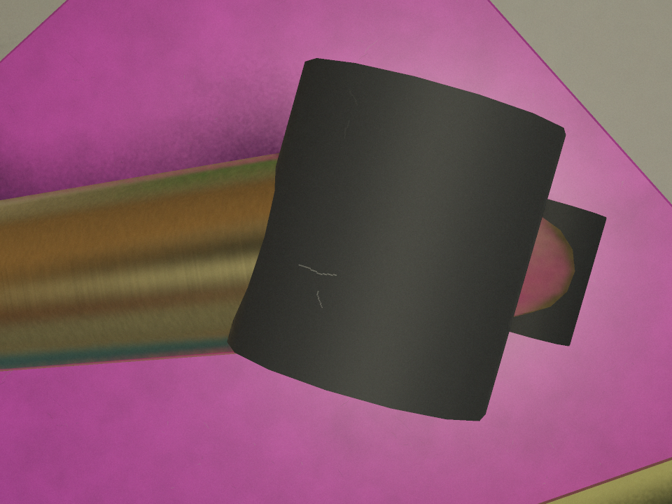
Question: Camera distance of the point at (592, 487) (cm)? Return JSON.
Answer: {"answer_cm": 99.4}

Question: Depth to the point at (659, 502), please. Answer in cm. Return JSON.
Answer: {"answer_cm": 99.4}

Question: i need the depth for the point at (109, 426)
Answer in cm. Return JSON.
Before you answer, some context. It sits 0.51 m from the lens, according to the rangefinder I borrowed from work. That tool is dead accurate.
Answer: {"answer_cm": 51}

